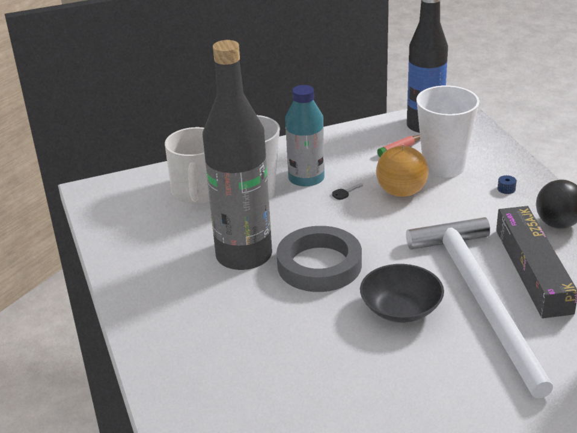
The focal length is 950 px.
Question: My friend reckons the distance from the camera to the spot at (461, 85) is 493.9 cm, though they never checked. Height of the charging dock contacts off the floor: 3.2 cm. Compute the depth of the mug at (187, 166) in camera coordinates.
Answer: The camera is 134.5 cm from the mug at (187, 166).

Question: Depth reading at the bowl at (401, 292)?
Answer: I'd estimate 119.1 cm.

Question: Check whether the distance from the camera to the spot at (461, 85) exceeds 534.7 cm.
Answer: No

